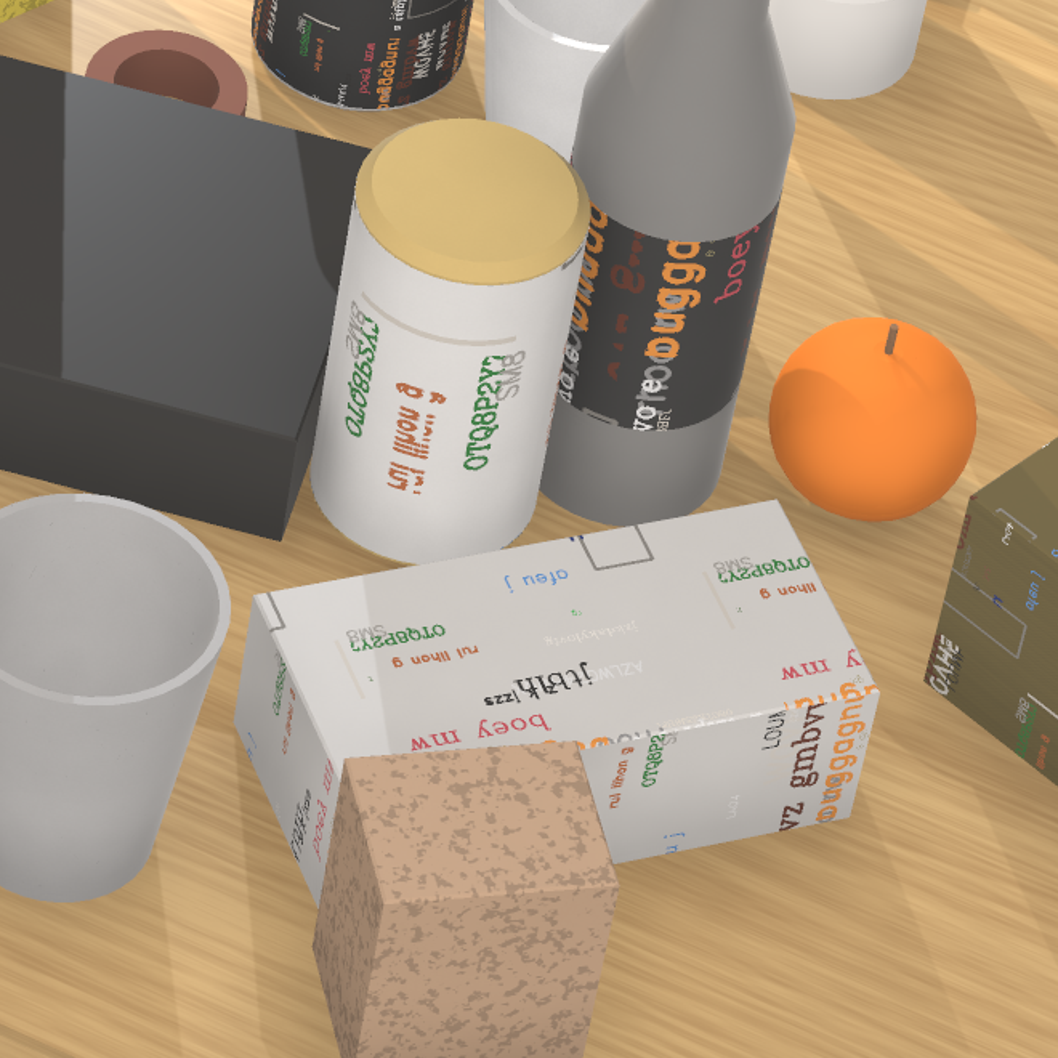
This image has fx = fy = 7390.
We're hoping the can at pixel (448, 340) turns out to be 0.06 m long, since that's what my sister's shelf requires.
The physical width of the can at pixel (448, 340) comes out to 0.06 m.
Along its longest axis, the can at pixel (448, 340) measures 0.13 m.
